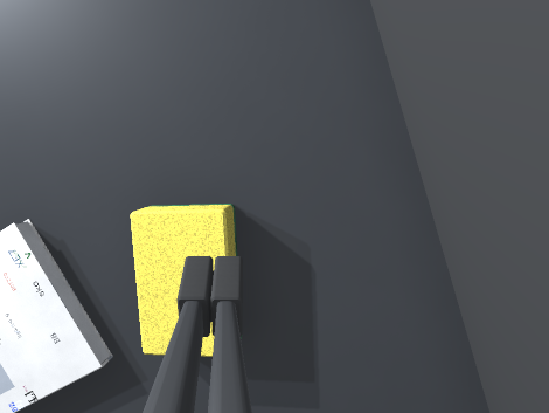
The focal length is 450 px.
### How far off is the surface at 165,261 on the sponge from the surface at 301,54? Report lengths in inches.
7 in

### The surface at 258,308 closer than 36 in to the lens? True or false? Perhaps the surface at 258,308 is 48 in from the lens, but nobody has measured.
True

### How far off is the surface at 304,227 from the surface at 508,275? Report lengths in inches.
7 in

